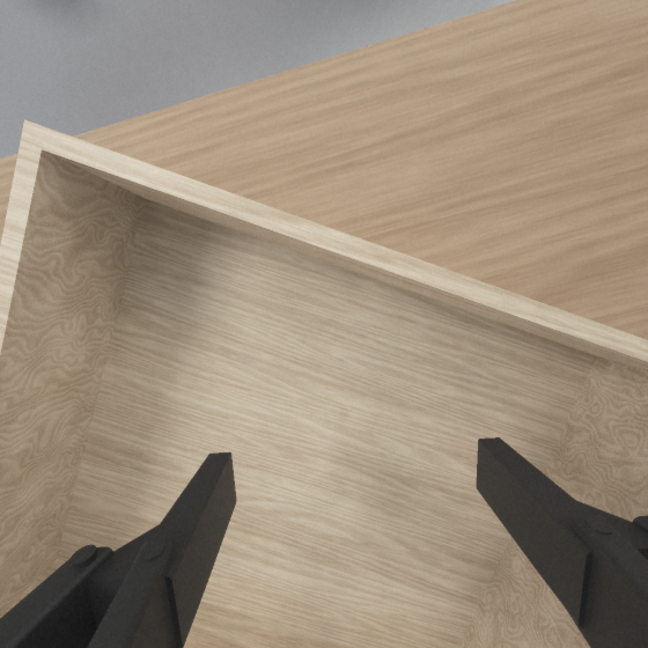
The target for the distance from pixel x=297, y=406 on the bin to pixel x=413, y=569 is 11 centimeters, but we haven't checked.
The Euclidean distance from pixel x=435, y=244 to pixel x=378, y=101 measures 7.8 centimeters.
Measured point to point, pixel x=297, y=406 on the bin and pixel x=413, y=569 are 12.7 centimeters apart.
